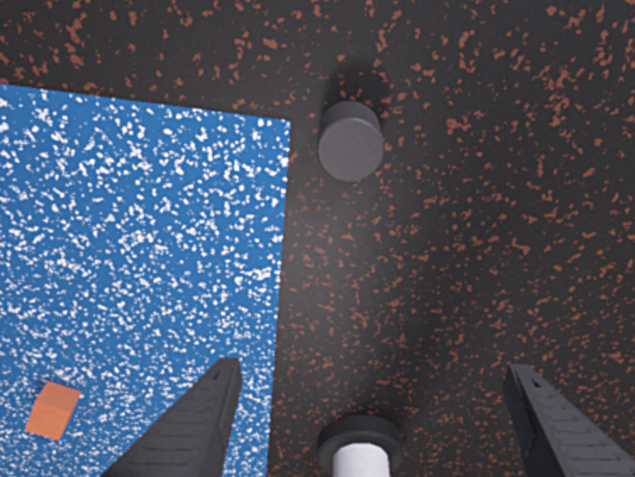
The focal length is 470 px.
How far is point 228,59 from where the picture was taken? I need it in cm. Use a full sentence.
The z-distance from the camera to point 228,59 is 28.5 centimeters.
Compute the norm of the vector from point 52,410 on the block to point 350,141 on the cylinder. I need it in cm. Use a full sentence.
A straight line from point 52,410 on the block to point 350,141 on the cylinder would be 36.7 centimeters long.
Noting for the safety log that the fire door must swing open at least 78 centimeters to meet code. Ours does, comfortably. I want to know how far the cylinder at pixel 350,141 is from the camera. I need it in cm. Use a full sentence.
The cylinder at pixel 350,141 sits 27.5 centimeters from the camera.
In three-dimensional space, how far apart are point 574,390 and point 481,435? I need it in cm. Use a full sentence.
The segment joining point 574,390 and point 481,435 has a length of 10.5 centimeters.
